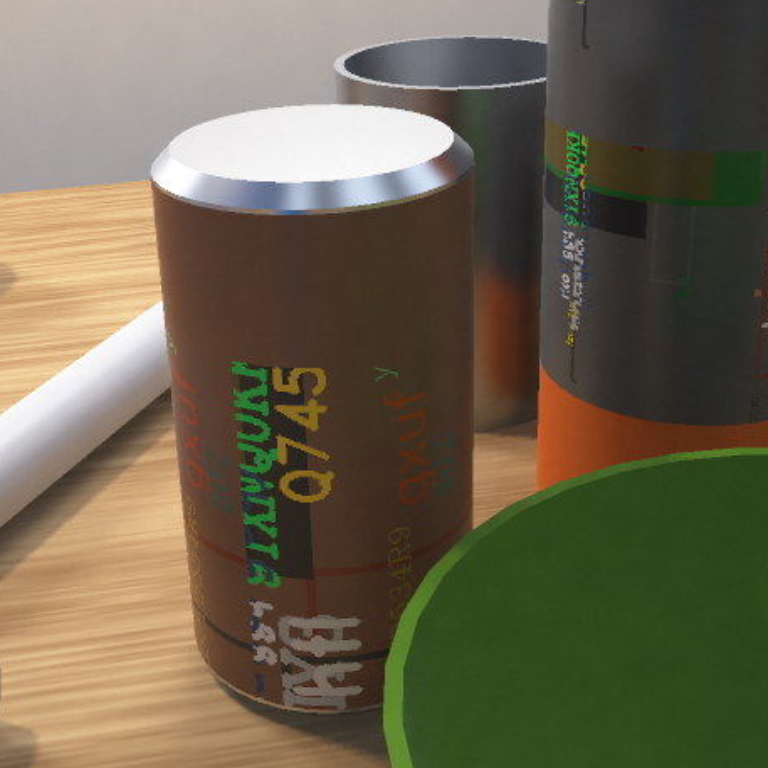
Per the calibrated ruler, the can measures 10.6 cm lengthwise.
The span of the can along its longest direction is 10.6 cm.
